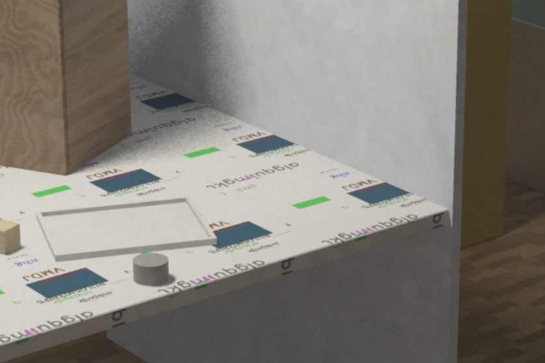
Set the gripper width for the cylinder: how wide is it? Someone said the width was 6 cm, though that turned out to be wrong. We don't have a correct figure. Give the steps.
Distance from the camera ~ 309.8 cm
Edge pixels: (133, 269), (168, 269)
Apparent size = 168 - 133 = 35 px
Focal length ~ 2000 px
Real size = distance from the camera * apparent size / focal length = 309.8 * 35 / 2000 = 5.4 cm
